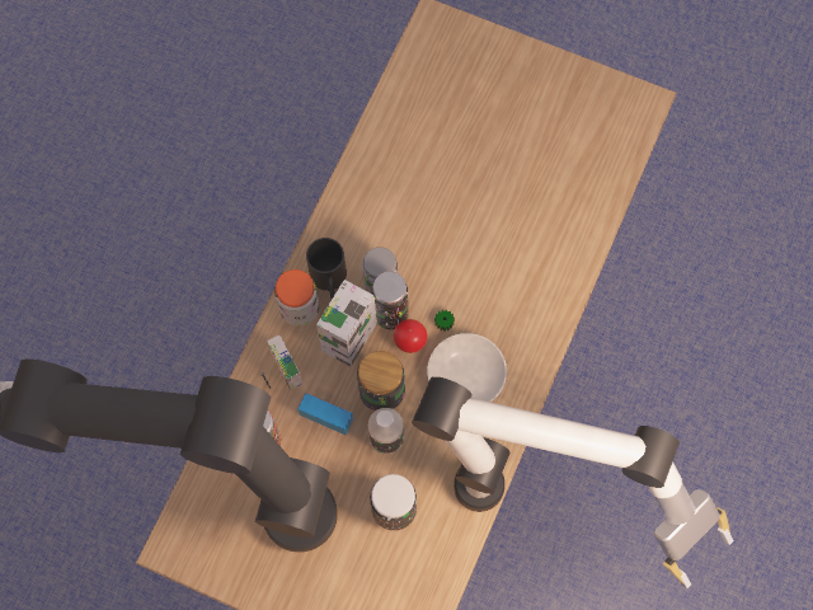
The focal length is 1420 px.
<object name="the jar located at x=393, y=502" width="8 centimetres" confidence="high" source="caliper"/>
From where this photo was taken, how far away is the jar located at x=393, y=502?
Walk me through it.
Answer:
Actual span = 8.0 cm (from the question)
Edges: (370, 502), (416, 502)
Span in pixels = 416 − 370 = 46 px
Distance from the camera = focal length × actual span / span in pixels = 1420 × 8.0 / 46 = 247.0 cm
